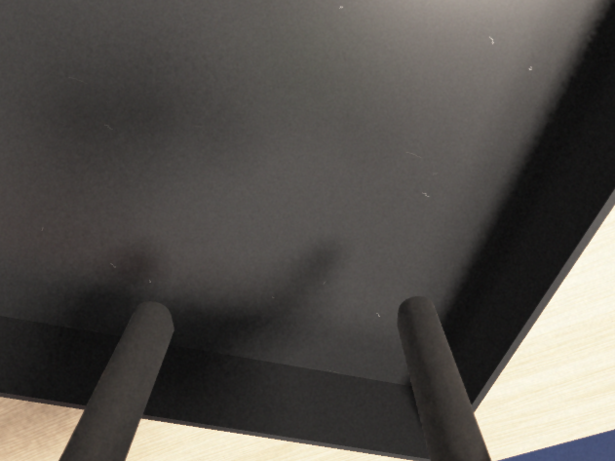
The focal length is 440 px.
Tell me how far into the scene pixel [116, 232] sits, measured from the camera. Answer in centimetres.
That's 20.9 cm.
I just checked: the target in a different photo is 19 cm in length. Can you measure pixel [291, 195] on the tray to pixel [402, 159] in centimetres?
My estimate is 5 cm.
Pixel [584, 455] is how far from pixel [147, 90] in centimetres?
Estimated: 181.6 cm.
